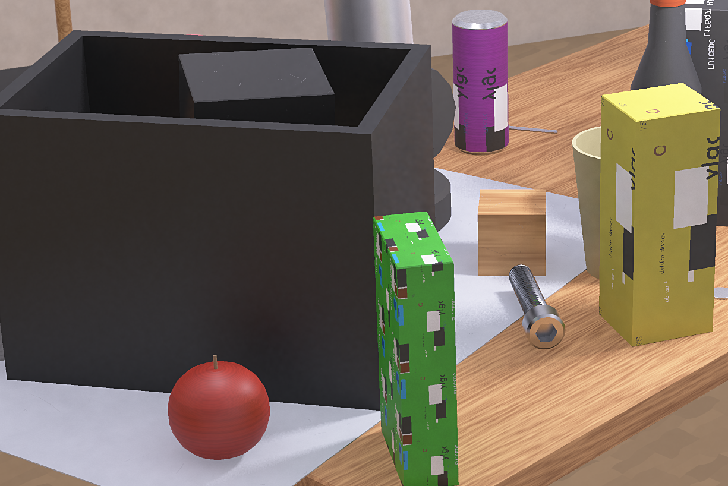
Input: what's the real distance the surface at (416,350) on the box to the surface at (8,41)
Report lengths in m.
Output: About 3.6 meters
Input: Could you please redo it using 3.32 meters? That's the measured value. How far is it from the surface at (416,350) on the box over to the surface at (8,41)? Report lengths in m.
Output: 3.32 meters
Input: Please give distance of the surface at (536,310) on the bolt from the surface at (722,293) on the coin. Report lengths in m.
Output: About 0.17 meters
